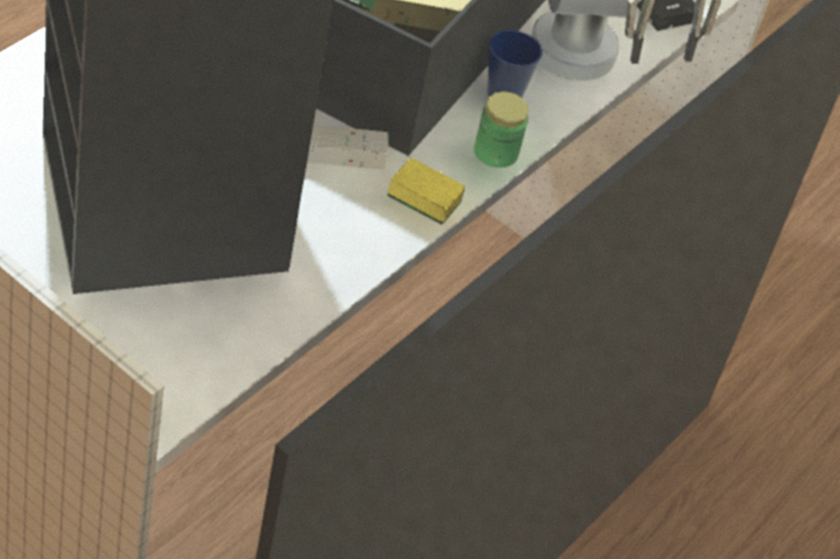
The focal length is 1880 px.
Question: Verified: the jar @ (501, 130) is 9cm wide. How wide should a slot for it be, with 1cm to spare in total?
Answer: 10cm.

